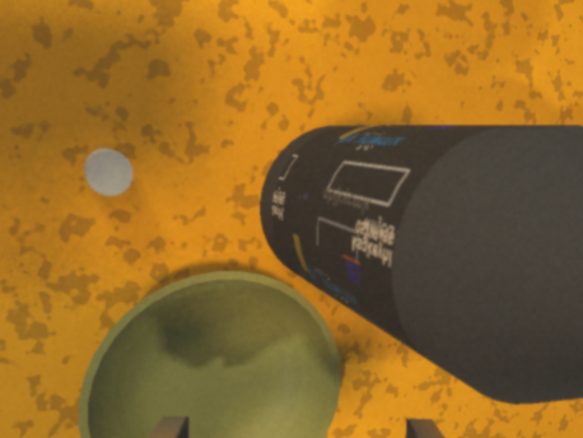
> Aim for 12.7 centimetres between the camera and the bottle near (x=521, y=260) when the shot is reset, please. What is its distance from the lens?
10.5 centimetres
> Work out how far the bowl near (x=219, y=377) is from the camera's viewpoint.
22.3 centimetres
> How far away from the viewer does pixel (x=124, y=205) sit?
20.4 centimetres
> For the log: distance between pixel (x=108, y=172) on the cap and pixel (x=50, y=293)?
5.3 centimetres
